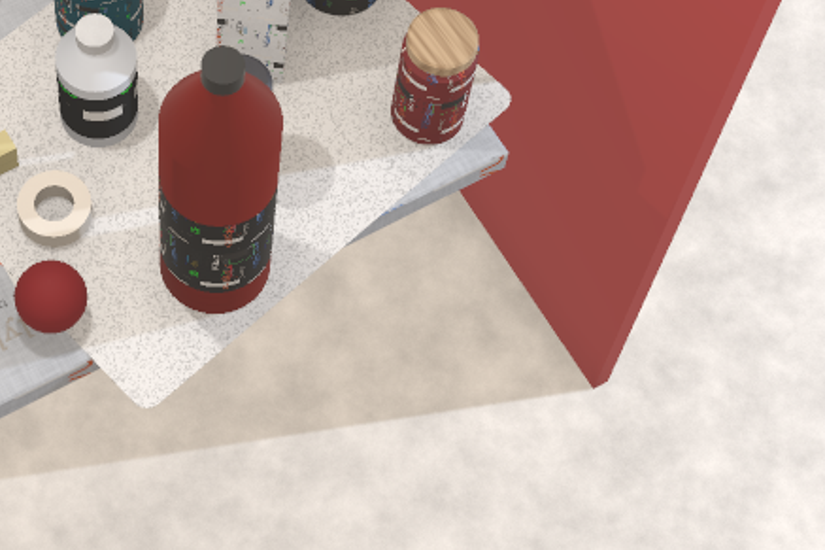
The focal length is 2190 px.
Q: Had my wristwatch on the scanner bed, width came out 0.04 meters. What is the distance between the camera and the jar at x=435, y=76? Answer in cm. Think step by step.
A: Physical size ~ 5.7 cm
Endpoints: (398, 67), (470, 84)
Size in the image = sqrt((470 - 398)**2 + (84 - 67)**2) = 74 px
Depth = focal length * physical size / size in the image = 2190 * 5.7 / 74 = 168.7 cm
